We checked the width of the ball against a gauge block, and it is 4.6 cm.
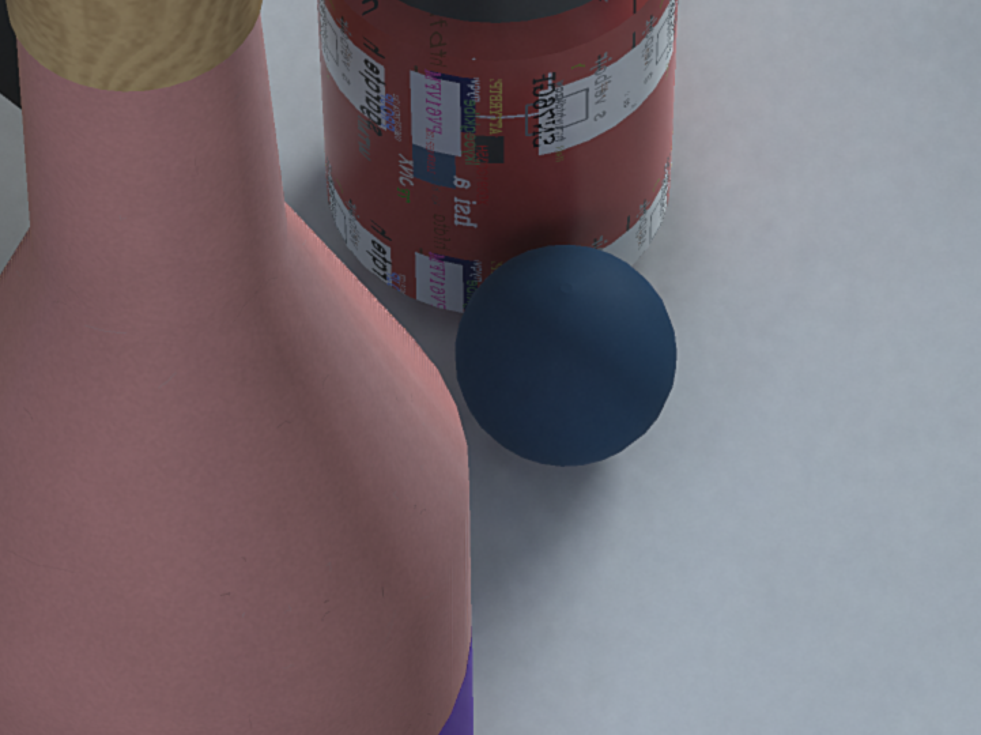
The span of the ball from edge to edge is 4.6 cm.
